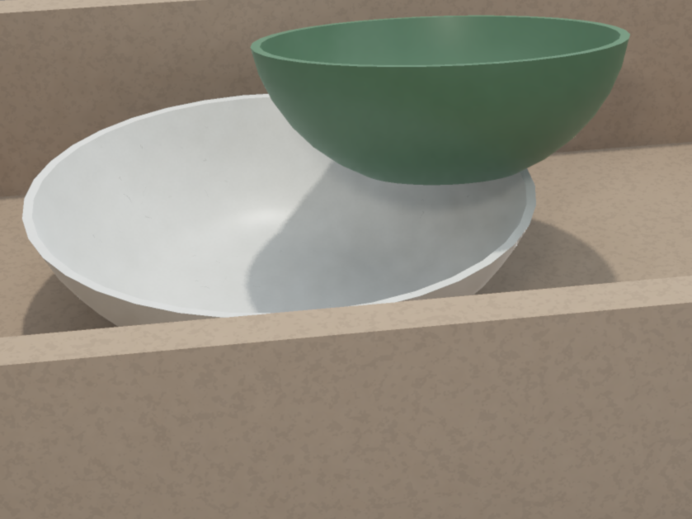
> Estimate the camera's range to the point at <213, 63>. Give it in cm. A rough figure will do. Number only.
67
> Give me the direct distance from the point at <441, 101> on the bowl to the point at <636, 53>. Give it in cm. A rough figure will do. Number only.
19
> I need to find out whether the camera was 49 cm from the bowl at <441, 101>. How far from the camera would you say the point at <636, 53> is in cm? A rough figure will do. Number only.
69
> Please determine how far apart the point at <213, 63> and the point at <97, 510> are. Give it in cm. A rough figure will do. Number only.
25
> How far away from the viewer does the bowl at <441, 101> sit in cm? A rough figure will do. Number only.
53
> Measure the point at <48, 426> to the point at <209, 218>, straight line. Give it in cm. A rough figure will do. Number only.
21
